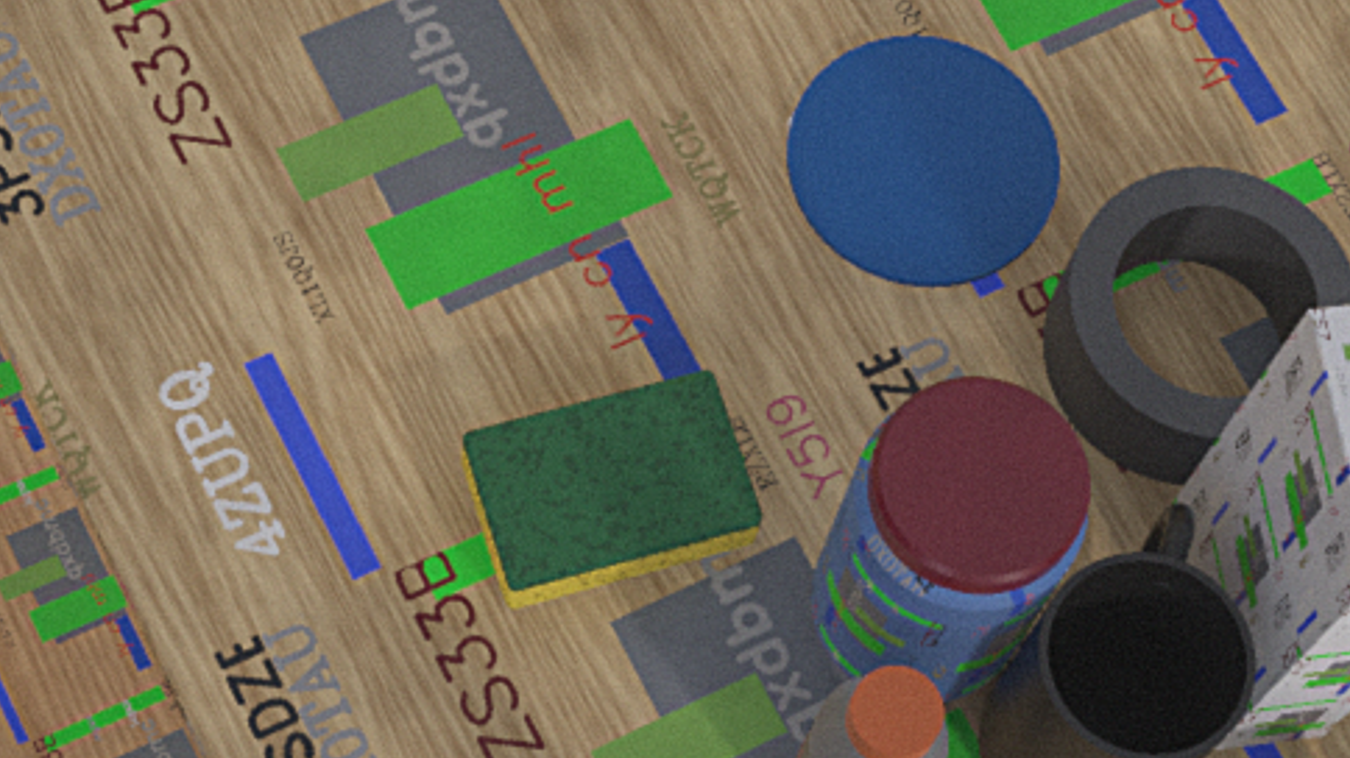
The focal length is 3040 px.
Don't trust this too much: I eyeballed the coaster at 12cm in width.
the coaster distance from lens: 115.2cm
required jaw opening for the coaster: 10.4cm
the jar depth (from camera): 96.4cm
